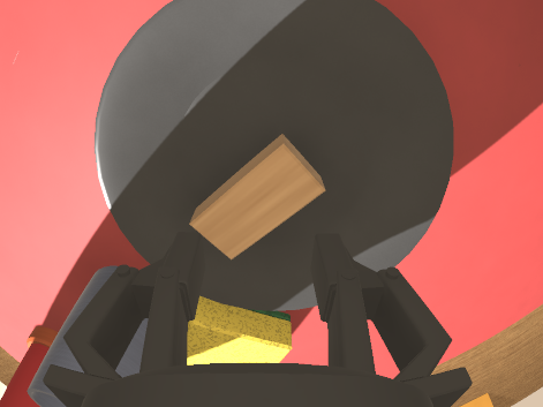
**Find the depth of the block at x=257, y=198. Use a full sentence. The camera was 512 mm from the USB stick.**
Along the camera's viewing axis, the block at x=257, y=198 is 141 mm out.

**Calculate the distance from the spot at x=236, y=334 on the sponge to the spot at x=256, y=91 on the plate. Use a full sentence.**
The straight-line distance between the spot at x=236, y=334 on the sponge and the spot at x=256, y=91 on the plate is 146 mm.

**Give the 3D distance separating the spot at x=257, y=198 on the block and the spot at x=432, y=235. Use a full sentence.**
The Euclidean distance from the spot at x=257, y=198 on the block to the spot at x=432, y=235 measures 124 mm.

